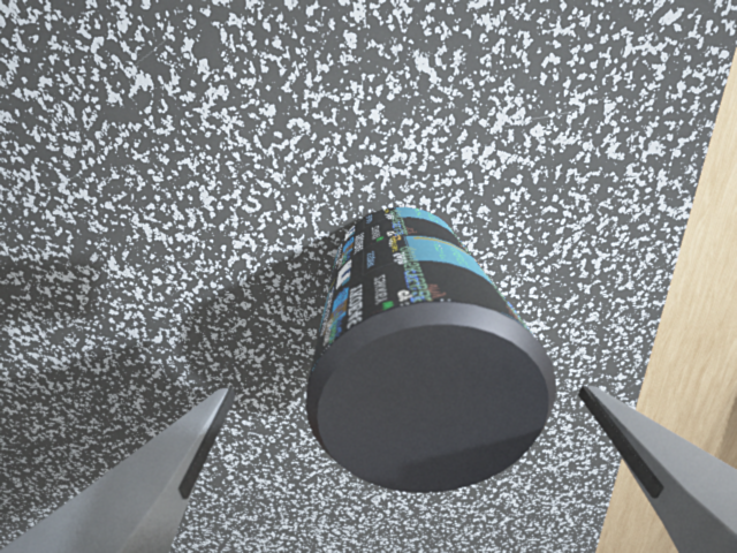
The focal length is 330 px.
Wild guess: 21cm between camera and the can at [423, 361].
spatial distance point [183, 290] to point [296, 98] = 12.8cm
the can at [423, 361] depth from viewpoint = 8.7cm
